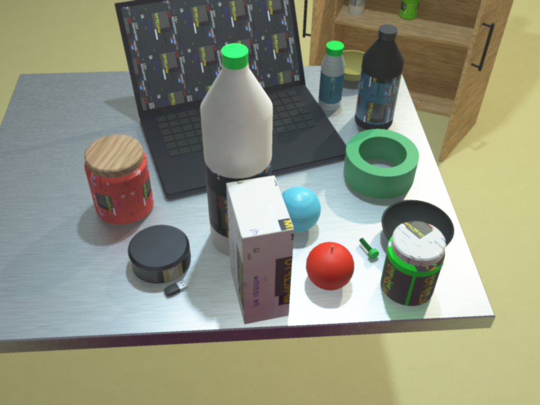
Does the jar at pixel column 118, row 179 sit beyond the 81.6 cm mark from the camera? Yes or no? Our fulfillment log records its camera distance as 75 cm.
no

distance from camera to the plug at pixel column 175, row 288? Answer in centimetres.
72.9

